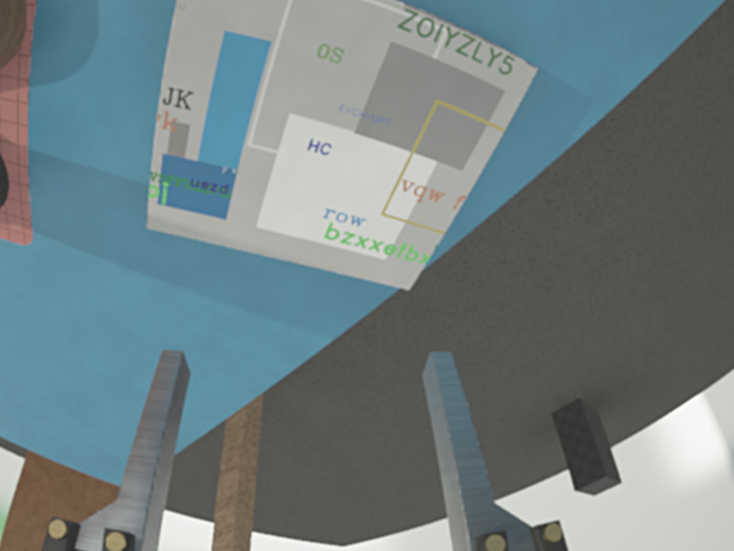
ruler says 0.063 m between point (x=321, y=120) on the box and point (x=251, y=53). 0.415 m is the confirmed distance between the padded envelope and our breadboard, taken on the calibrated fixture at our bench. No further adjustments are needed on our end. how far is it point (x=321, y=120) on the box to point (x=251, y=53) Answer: 0.063 m
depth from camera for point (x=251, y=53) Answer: About 0.224 m
